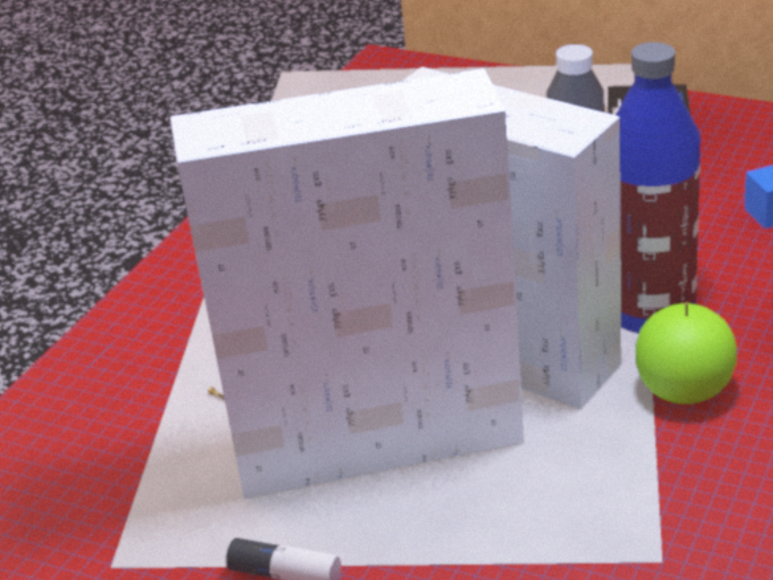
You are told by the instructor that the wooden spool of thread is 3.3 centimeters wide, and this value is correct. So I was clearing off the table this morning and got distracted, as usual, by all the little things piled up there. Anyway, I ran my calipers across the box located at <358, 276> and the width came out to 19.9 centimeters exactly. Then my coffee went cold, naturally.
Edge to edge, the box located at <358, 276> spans 19.9 centimeters.
